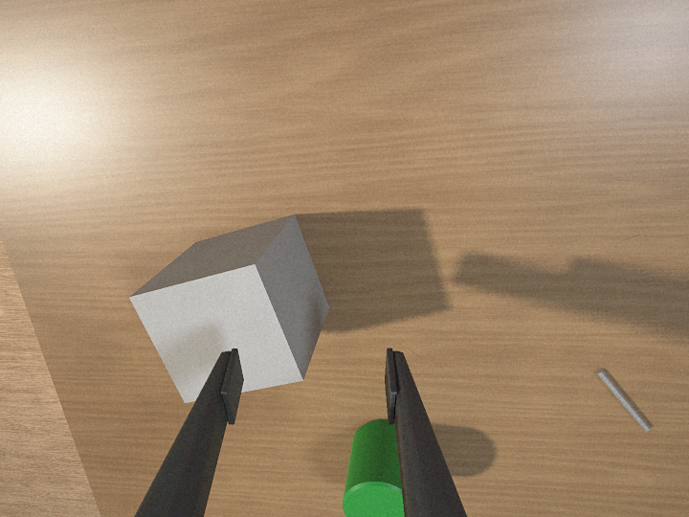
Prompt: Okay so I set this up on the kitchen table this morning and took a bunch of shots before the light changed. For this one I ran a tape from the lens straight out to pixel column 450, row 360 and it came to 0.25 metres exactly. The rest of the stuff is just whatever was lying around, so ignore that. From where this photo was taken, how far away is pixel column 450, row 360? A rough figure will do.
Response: 0.25 metres

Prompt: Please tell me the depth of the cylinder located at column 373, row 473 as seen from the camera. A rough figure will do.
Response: 0.24 metres

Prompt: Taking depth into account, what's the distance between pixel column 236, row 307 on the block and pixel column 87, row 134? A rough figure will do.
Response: 0.12 metres

